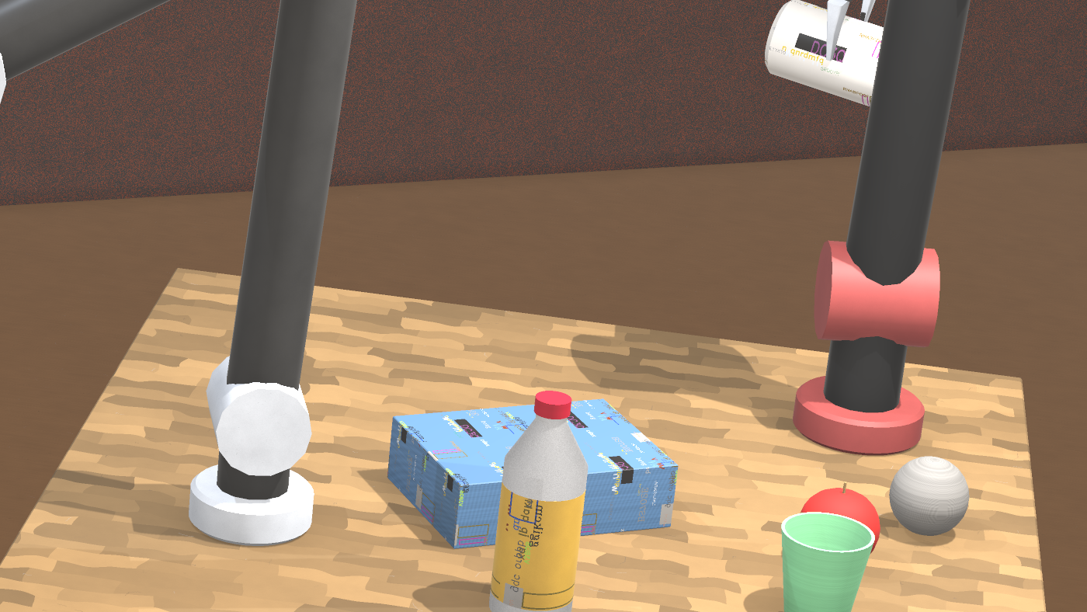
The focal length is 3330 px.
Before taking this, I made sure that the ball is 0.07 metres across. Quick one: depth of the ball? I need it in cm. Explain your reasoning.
Real size ~ 7.0 cm (given)
Opposite edges: (889, 496), (968, 496)
Size in the image = 968 - 889 = 79 px
Depth = focal length * real size / size in the image = 3330 * 7.0 / 79 = 295.1 cm
